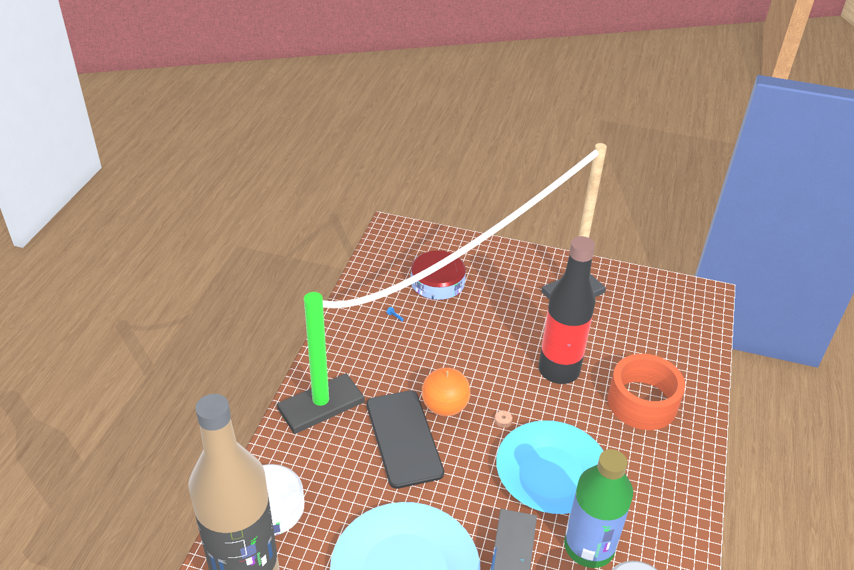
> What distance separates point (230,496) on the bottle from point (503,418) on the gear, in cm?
44.2 centimeters.
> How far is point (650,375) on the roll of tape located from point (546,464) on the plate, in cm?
21.6 centimeters.
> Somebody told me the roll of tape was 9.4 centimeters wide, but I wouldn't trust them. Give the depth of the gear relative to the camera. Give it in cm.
120.2 centimeters.
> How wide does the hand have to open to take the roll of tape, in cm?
9.2 centimeters.
